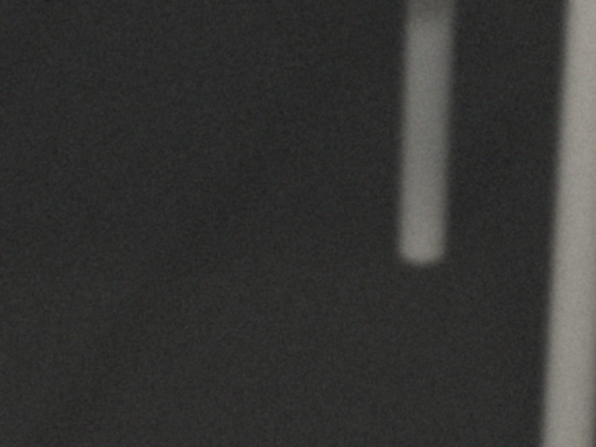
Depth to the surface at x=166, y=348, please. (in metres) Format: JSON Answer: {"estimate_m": 2.33}
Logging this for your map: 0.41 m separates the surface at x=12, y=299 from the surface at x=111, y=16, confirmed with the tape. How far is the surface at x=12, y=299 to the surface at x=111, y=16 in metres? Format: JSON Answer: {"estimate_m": 0.41}
